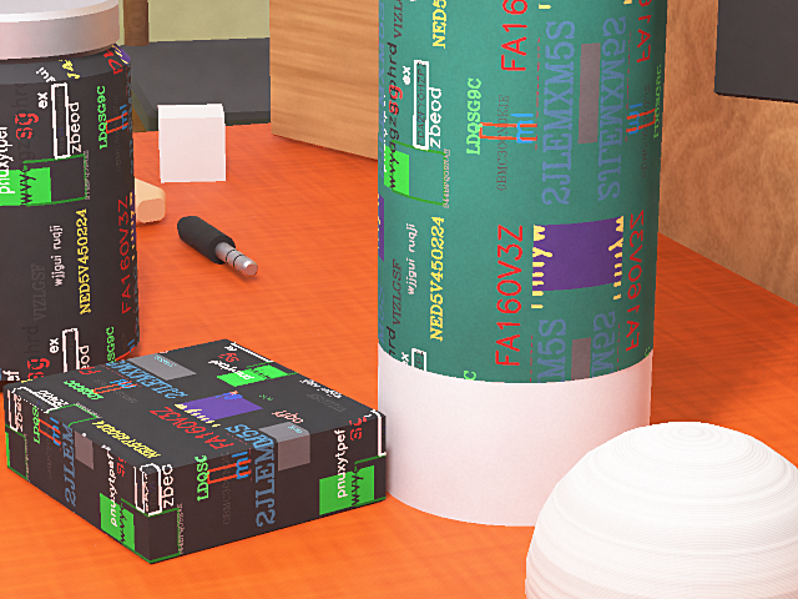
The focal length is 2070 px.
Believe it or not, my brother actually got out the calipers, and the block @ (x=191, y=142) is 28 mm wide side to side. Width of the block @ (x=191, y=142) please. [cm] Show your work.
Real size ≈ 2.8 cm (from the question)
So the width is 2.8 cm.
